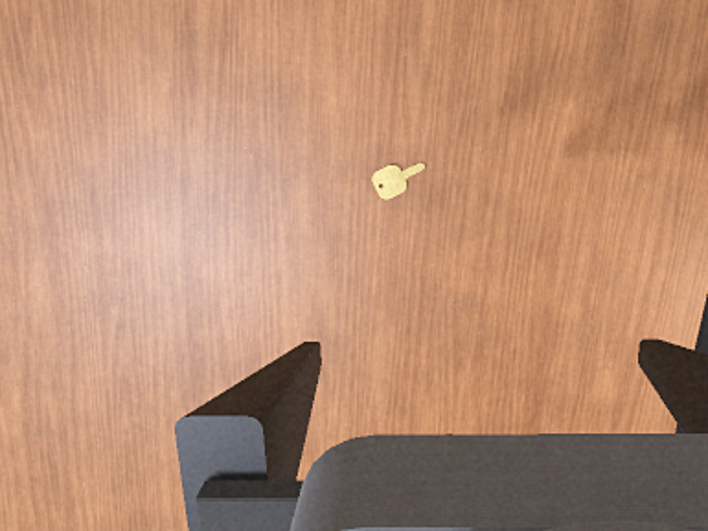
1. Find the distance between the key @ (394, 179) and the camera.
405 millimetres
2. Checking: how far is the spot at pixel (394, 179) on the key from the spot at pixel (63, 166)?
263 millimetres
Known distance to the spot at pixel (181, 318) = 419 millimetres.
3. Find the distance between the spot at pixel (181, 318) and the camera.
419 millimetres
